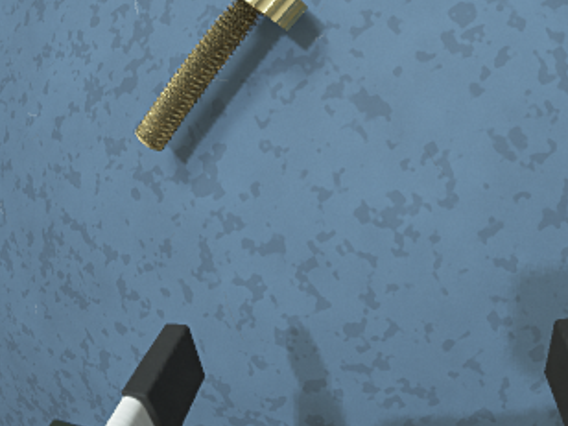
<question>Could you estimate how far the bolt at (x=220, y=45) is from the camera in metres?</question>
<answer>0.175</answer>
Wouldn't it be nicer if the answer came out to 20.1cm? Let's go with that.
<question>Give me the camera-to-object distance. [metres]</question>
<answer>0.175</answer>
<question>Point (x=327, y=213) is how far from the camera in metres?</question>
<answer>0.191</answer>
